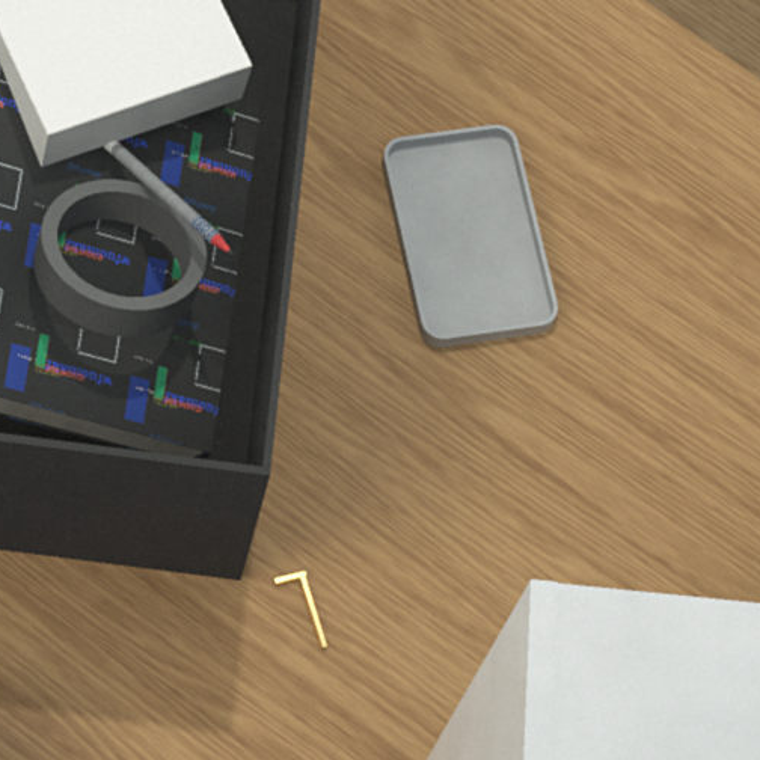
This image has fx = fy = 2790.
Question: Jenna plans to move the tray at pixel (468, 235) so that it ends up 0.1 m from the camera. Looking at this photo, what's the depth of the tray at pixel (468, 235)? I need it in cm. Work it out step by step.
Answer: Real span ≈ 8.6 cm
Endpoints: (402, 250), (535, 220)
Apparent span = √((535 − 402)² + (250 − 220)²) = 136 px
Distance from the camera = focal length × real span ÷ apparent span = 2790 × 8.6 ÷ 136 = 176.4 cm
